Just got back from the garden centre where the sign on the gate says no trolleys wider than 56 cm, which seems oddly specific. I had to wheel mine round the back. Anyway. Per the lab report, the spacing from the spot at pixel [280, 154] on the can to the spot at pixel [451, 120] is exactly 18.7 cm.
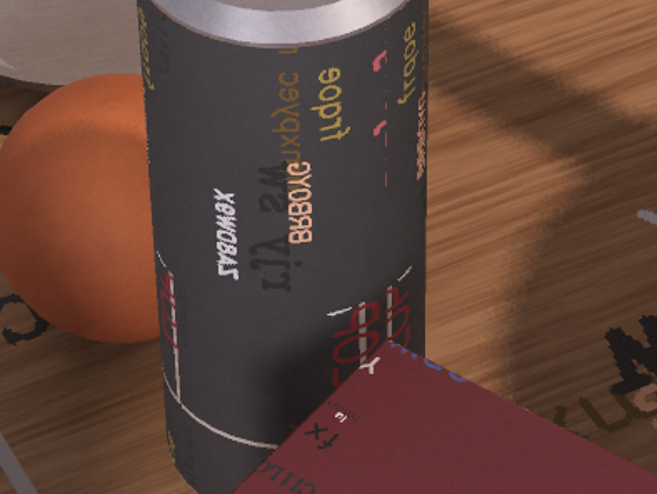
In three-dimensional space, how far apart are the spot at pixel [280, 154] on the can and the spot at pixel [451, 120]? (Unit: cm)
18.7 cm.
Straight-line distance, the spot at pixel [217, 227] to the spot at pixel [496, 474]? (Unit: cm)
8.5 cm.
